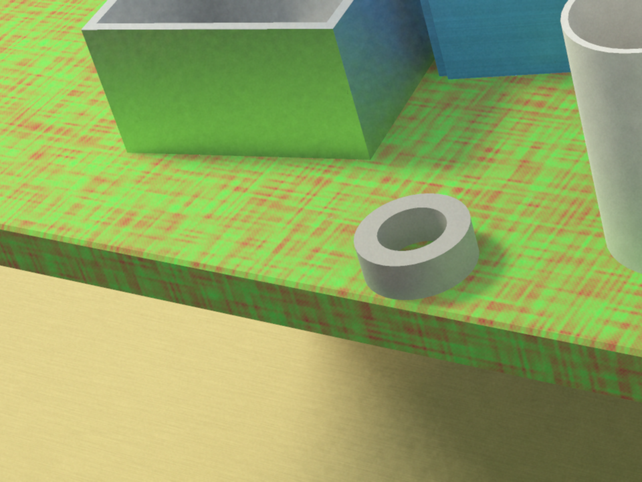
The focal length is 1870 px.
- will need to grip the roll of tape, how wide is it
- 5.2 centimetres wide.
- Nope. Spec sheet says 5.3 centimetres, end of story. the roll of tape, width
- Based on your figure, 5.3 centimetres.
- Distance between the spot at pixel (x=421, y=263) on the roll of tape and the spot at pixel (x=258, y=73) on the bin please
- It comes to 16.1 centimetres.
